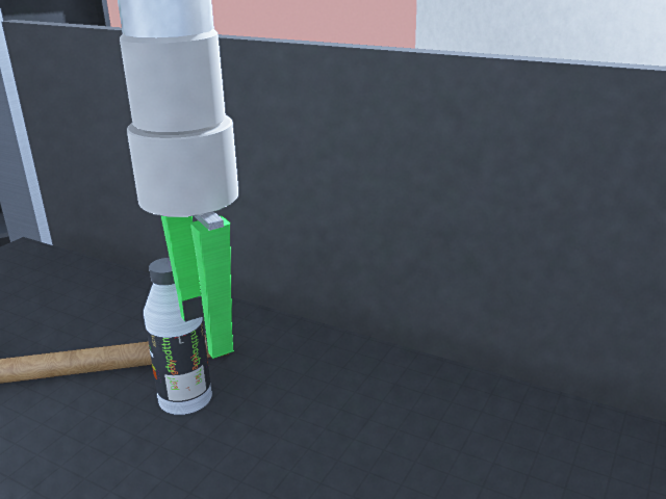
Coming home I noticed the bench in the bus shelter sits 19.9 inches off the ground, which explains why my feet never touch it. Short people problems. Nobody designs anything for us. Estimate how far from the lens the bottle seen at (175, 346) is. 24.2 inches.
